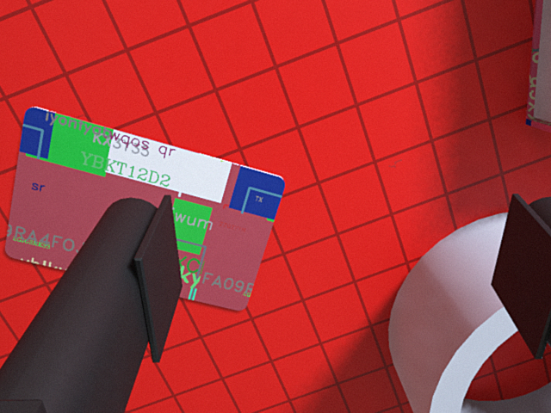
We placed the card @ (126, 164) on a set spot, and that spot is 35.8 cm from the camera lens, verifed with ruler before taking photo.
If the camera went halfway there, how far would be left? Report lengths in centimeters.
17.9cm.
